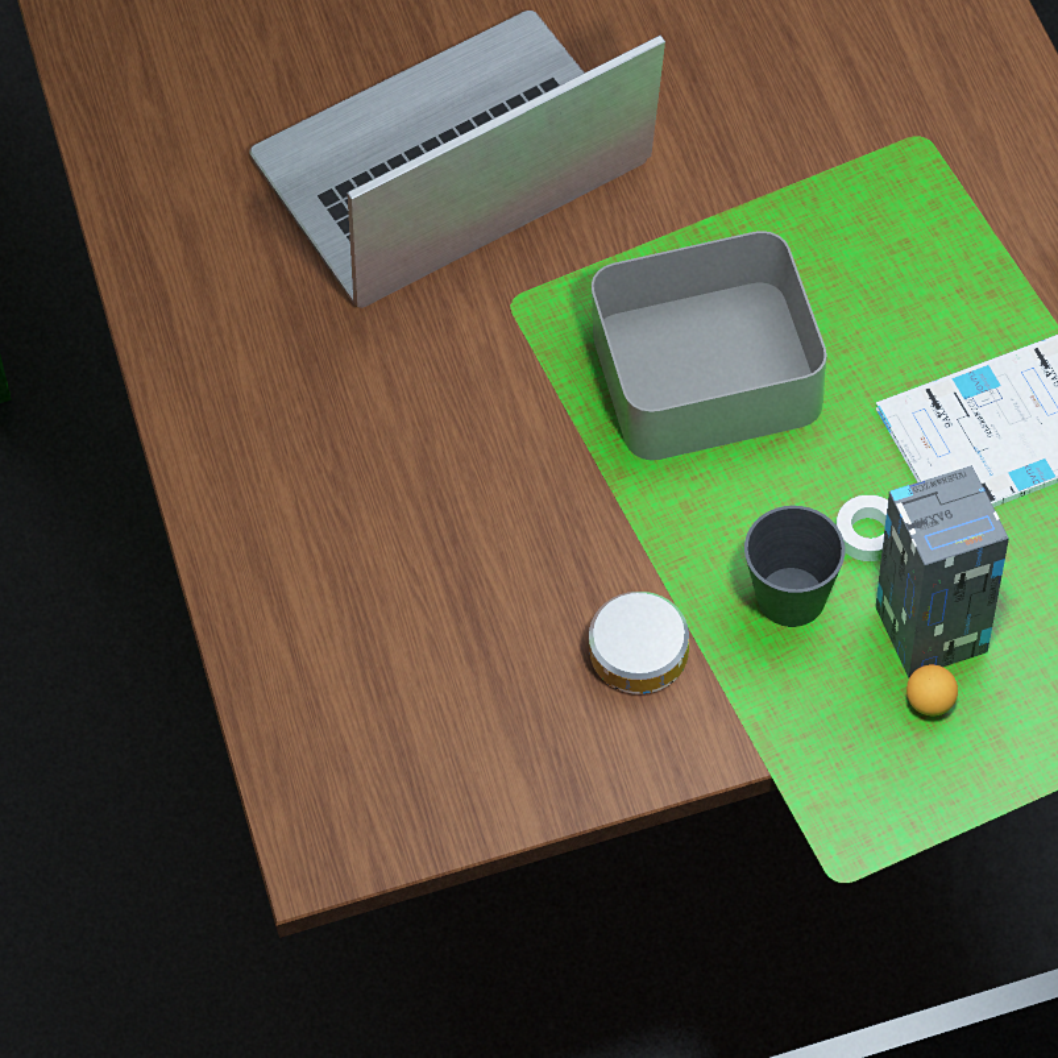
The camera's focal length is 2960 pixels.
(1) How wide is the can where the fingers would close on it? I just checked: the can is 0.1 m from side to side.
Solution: 0.1 m.
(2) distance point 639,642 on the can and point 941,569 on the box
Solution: About 0.34 m.
